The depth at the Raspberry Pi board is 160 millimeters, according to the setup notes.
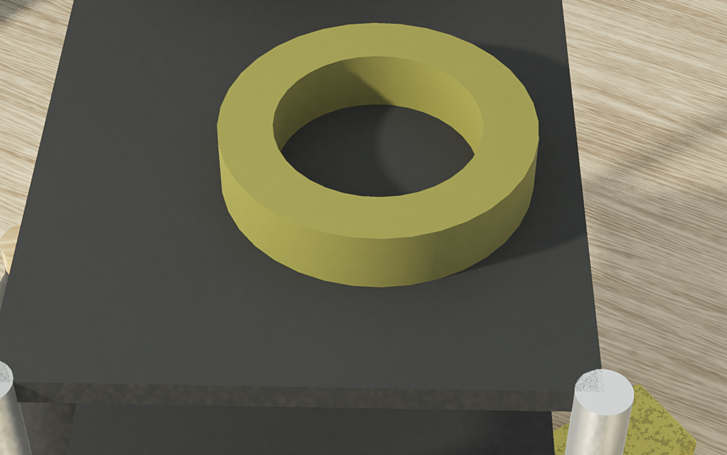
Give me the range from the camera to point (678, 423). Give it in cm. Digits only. 115
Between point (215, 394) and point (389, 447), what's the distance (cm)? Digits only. 16
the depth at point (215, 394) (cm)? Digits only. 53.3
